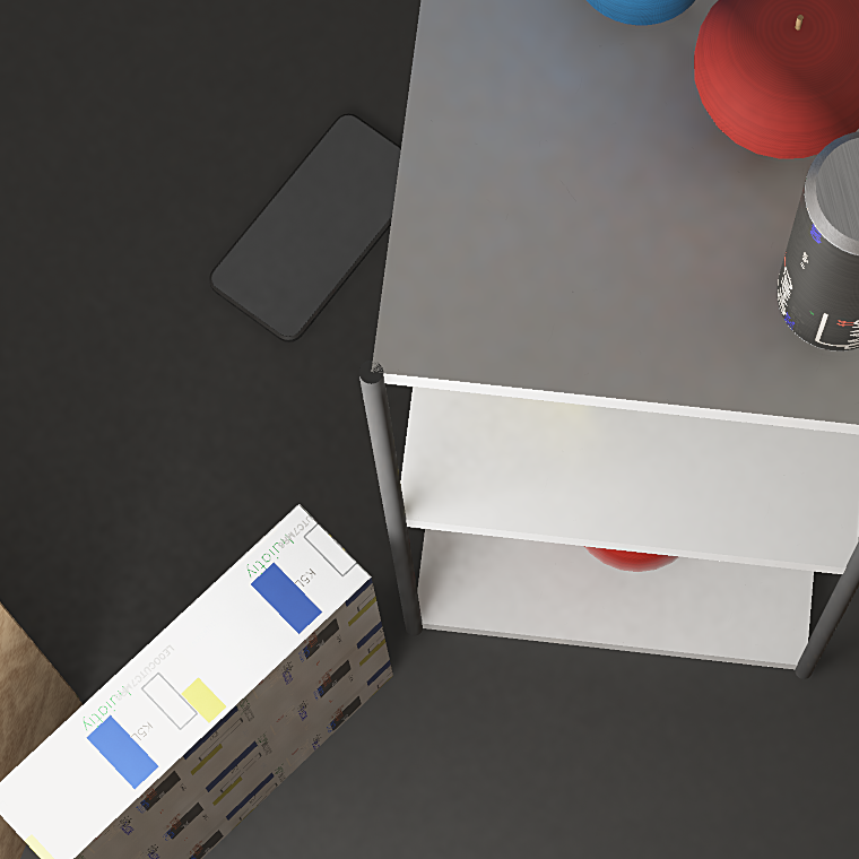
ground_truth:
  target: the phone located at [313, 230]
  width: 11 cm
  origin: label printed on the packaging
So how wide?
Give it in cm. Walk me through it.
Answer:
Real size = 11.0 cm, as given
There's nothing to calculate: the width is 11.0 cm.
